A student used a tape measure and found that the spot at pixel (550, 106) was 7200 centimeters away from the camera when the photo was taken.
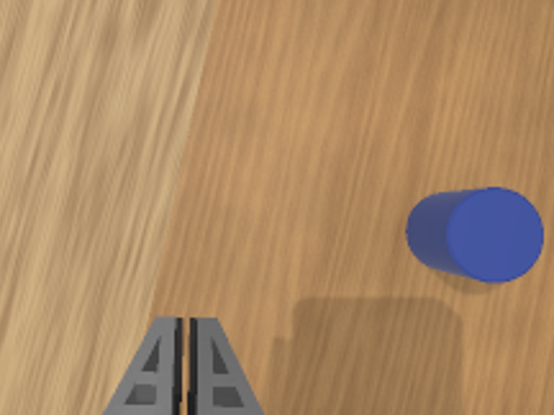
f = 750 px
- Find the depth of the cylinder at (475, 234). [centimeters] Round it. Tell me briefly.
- Around 25 centimeters.
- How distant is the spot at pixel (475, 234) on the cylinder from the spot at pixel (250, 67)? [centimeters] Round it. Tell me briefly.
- approx 11 centimeters
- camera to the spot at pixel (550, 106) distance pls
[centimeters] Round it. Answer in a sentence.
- Roughly 31 centimeters. The 7200 centimeters figure must have the wrong number or unit.
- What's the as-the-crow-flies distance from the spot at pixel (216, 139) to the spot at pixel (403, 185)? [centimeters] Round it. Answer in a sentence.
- It comes to 8 centimeters.
